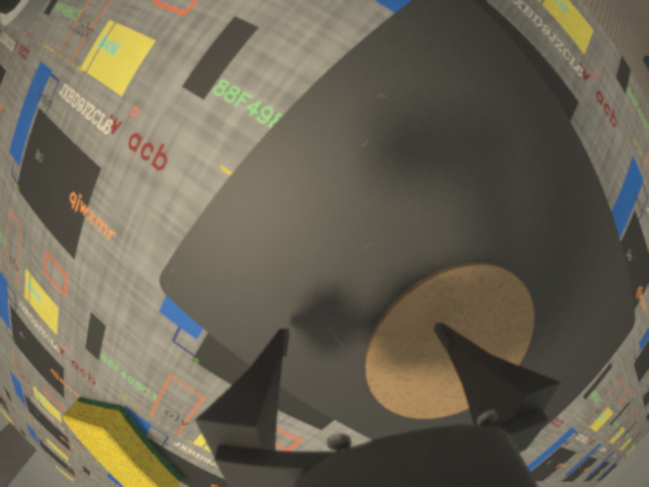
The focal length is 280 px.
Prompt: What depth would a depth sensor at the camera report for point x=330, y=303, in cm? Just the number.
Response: 12.4

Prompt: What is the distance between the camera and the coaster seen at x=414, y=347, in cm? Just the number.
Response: 12.5

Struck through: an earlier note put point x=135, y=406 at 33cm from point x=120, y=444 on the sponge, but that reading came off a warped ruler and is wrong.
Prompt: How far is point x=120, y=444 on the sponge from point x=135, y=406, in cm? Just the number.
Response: 3.7

